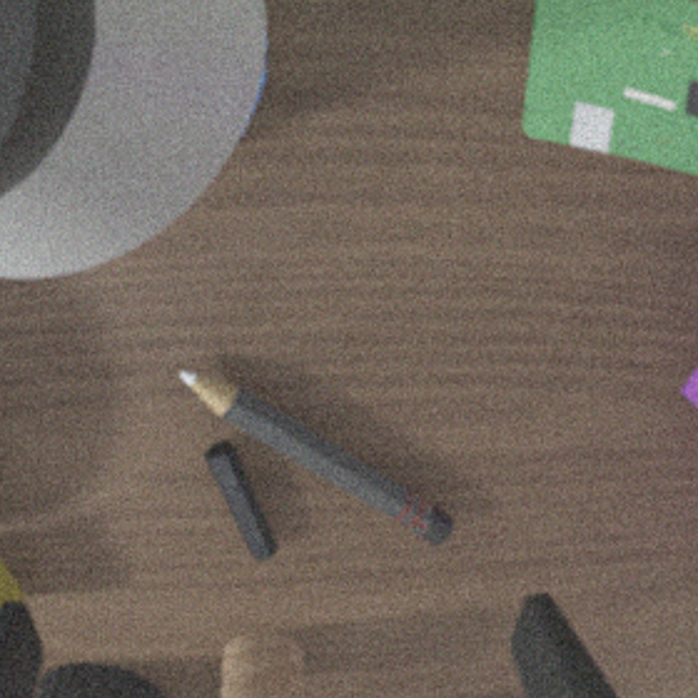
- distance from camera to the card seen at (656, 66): 14 cm
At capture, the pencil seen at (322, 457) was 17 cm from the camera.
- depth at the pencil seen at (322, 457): 17 cm
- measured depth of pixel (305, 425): 17.7 cm
